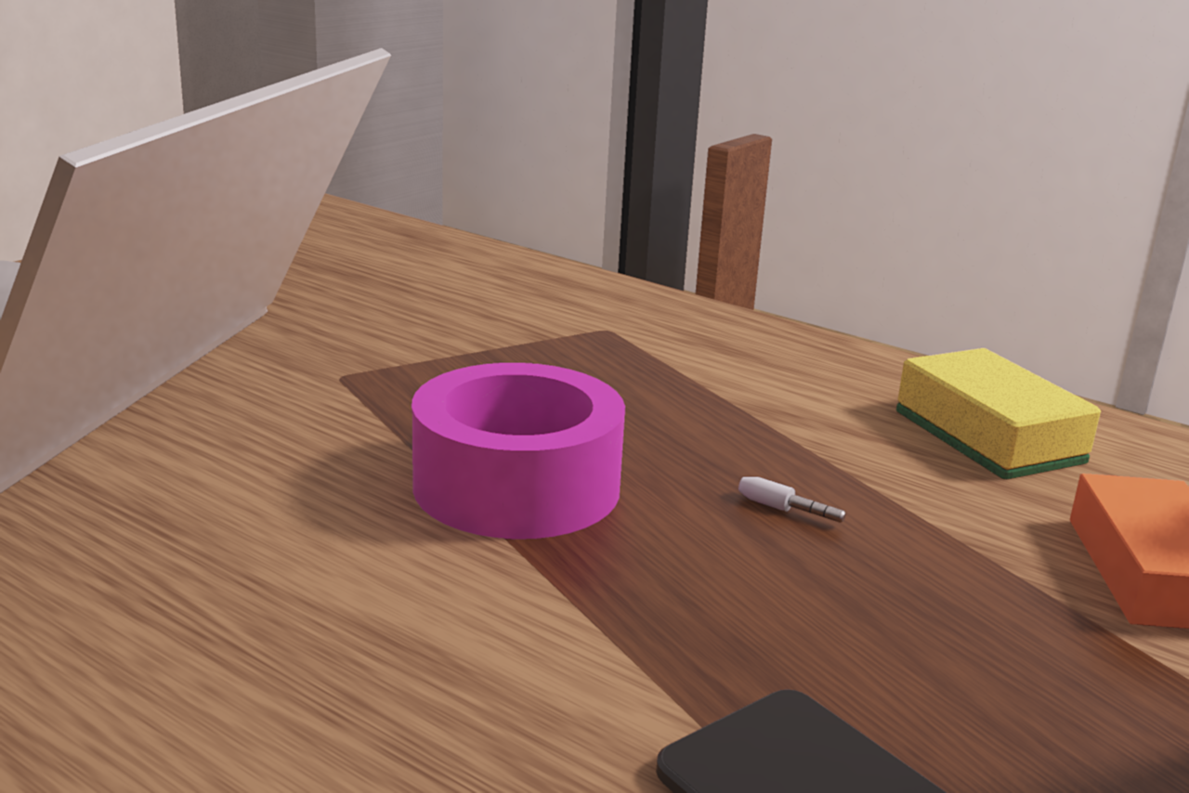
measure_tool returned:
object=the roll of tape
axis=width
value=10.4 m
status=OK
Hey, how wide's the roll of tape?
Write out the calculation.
10.4 m can't be right, so I'll go by the picture.
Distance ≈ 62.1 cm
Edges: (412, 450), (621, 450)
Size in the image = 621 - 412 = 209 px
Focal length ≈ 1250 px
Actual size = distance * size in the image / focal length = 62.1 * 209 / 1250 = 10.4 cm
